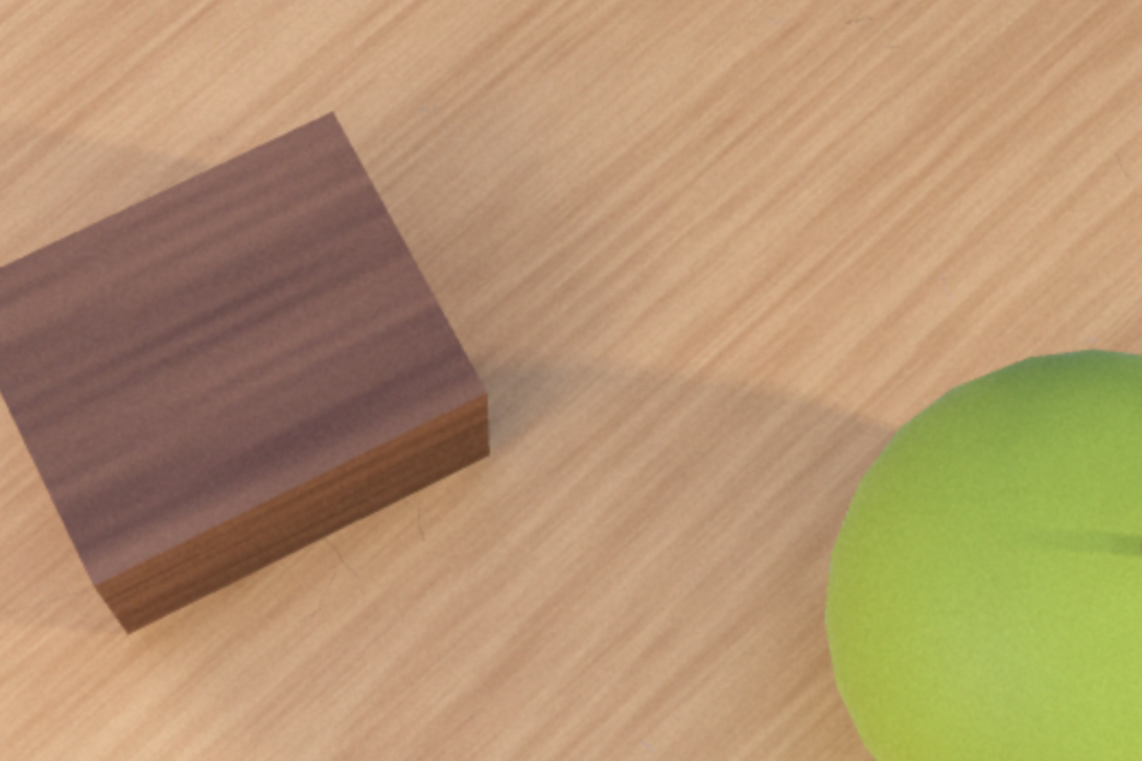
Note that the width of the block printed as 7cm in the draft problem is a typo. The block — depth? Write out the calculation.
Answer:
Actual span ≈ 5.8 cm
Endpoints: (36, 464), (423, 278)
Apparent span = sqrt((423 - 36)^2 + (464 - 278)^2) = 429 px
Focal length ≈ 2310 px
Depth = focal length * actual span / apparent span = 2310 * 5.8 / 429 = 31.2 cm
